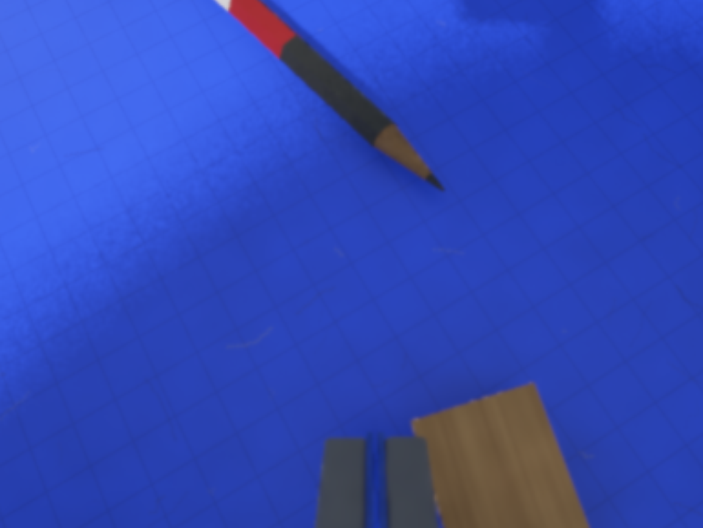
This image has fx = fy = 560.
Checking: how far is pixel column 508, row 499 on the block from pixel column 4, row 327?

about 134 mm

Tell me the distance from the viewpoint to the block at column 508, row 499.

about 119 mm

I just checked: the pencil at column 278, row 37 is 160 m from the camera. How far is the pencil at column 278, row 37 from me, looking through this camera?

160 m can't be right. It looks like about 161 mm.

